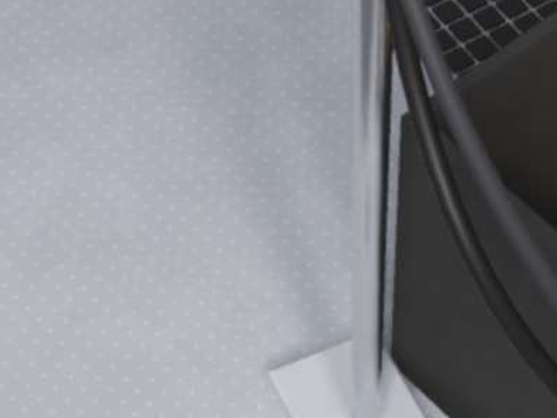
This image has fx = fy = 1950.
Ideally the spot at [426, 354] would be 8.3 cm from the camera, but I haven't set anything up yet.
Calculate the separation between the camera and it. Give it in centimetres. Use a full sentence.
The z-distance from the camera to the spot at [426, 354] is 108.6 cm.
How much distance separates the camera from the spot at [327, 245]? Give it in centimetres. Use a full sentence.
The spot at [327, 245] is at a depth of 118.6 cm.
